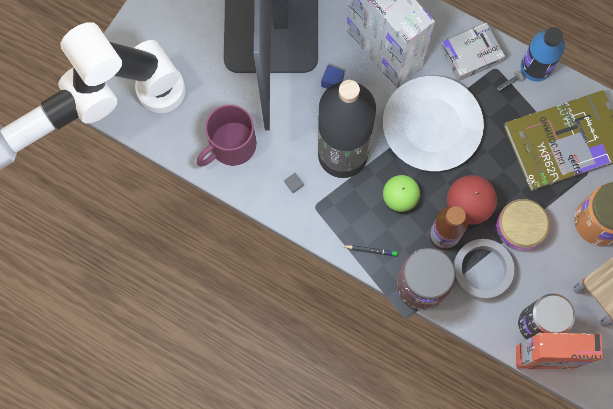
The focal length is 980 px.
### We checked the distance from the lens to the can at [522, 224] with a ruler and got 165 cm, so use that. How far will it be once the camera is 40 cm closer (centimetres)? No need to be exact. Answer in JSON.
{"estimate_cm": 125}

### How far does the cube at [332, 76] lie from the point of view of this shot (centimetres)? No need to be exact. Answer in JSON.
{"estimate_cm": 172}

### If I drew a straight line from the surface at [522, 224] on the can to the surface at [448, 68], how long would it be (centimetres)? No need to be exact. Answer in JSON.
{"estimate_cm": 32}

